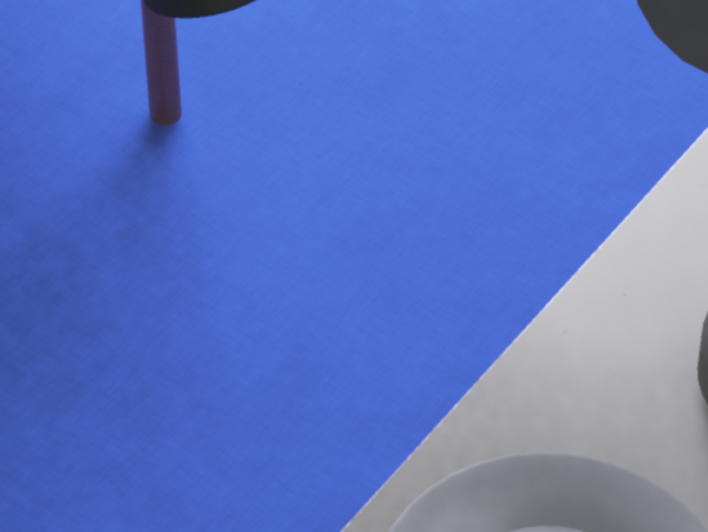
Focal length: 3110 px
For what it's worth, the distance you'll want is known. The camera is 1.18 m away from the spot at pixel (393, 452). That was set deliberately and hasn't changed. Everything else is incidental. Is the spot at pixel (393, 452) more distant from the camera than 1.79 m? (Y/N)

N

